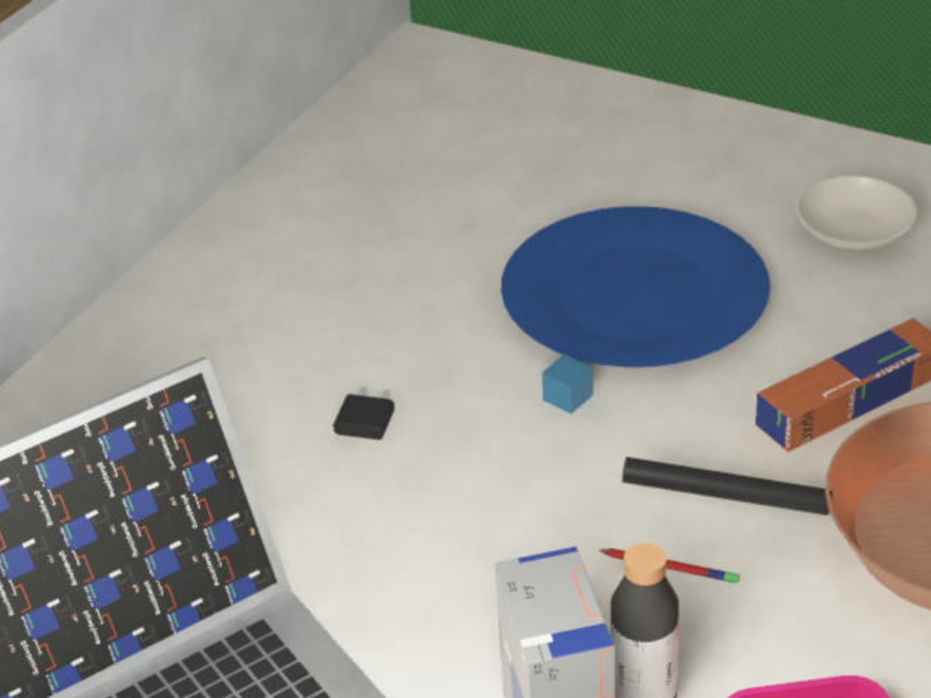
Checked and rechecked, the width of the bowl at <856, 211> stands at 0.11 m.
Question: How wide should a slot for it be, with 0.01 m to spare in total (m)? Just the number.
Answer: 0.12

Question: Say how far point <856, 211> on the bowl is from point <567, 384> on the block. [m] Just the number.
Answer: 0.39

